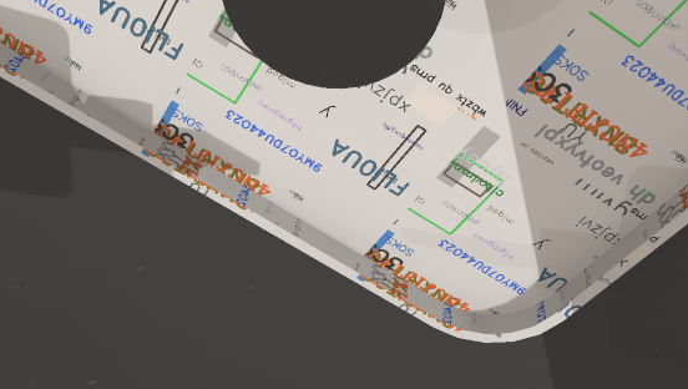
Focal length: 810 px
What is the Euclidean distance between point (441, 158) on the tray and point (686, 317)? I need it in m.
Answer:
Approx. 0.088 m
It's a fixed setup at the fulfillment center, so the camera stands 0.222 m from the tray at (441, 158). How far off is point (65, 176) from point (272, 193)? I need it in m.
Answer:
Approx. 0.067 m
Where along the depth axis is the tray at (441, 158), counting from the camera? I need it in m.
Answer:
0.222 m
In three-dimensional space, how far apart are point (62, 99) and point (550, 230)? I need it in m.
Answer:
Approx. 0.14 m
